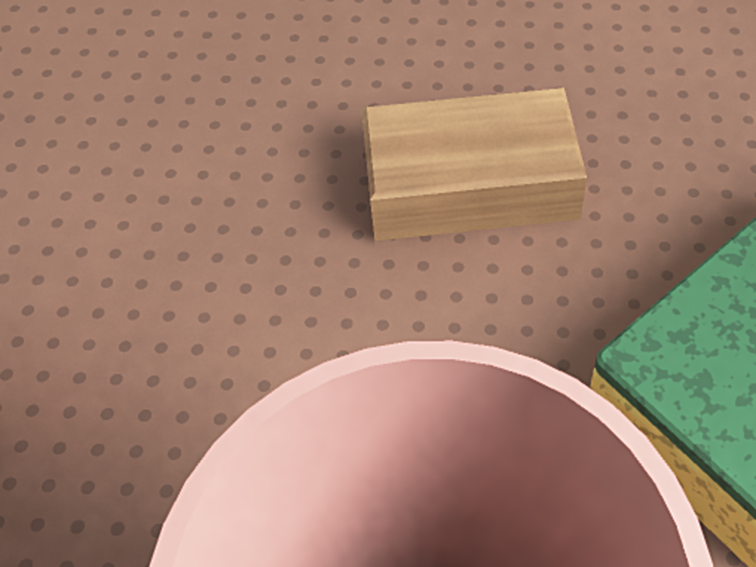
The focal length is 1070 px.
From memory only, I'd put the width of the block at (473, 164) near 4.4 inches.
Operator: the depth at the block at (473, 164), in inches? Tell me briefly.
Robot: 11 inches from the camera.
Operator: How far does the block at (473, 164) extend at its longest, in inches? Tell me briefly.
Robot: It measures roughly 2.2 inches.
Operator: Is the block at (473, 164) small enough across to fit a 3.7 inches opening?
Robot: Yes
